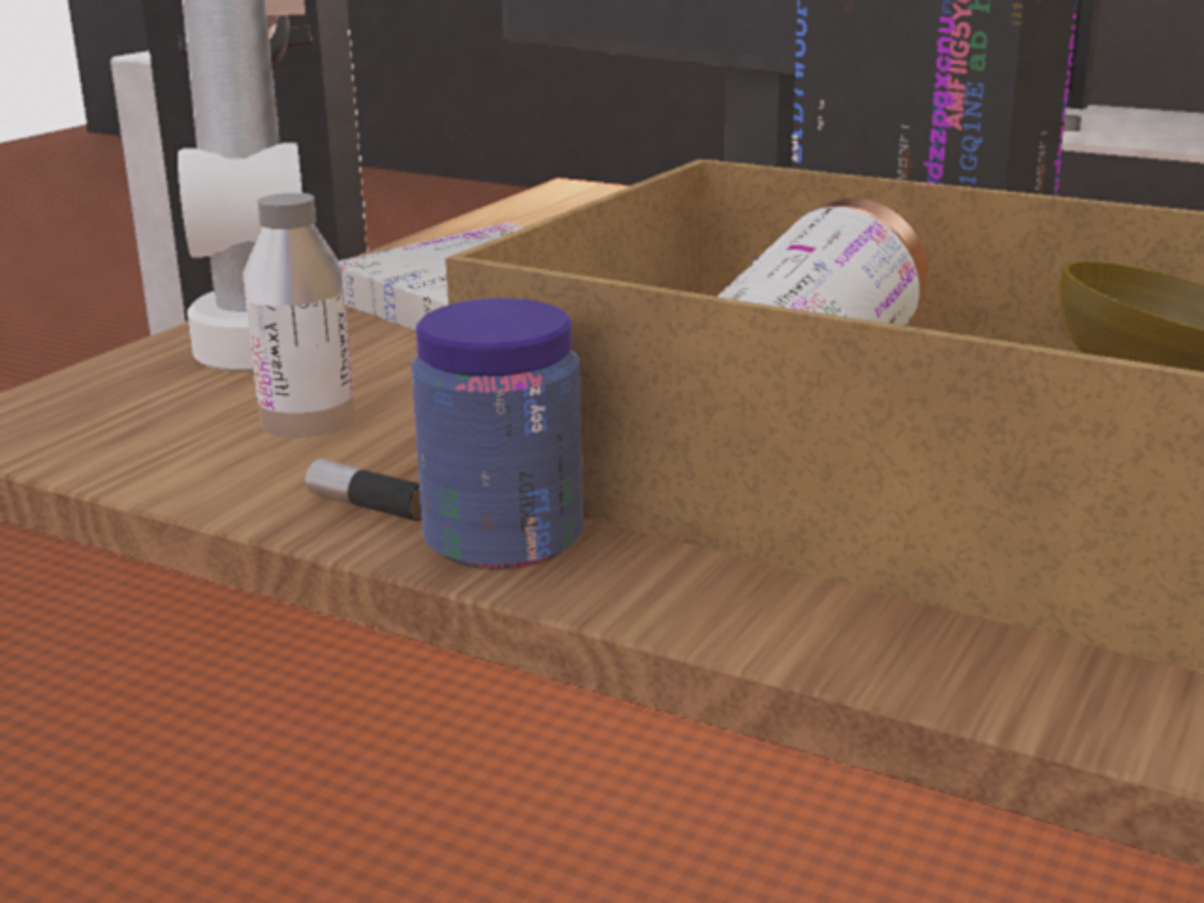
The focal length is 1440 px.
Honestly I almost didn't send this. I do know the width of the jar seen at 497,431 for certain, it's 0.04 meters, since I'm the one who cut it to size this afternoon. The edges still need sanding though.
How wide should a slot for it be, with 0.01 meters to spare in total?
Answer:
0.05 meters
